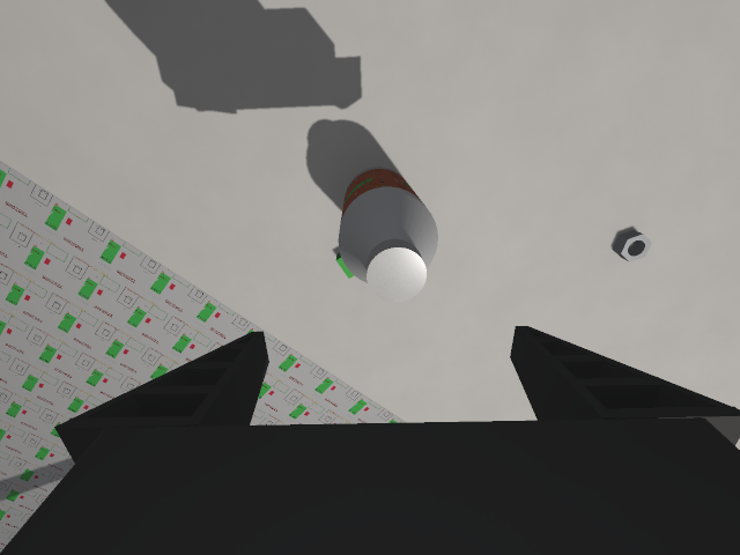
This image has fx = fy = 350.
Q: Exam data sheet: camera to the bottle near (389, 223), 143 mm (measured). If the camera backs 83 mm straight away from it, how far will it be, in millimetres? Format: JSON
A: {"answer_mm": 226}
